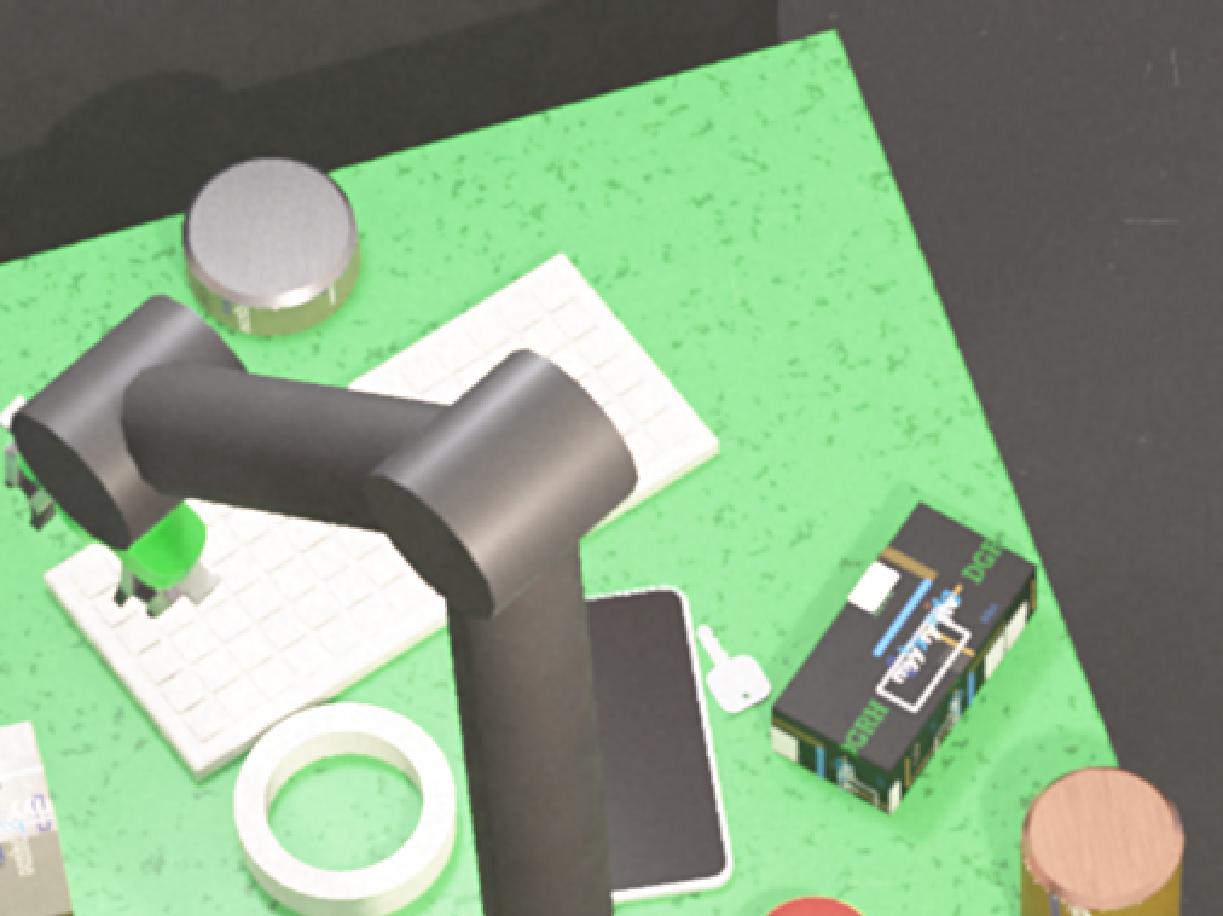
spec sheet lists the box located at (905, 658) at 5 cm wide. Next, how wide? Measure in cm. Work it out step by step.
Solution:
Real size ≈ 5.0 cm (your figure)
No estimate is needed, so the answer is 5.0 cm.
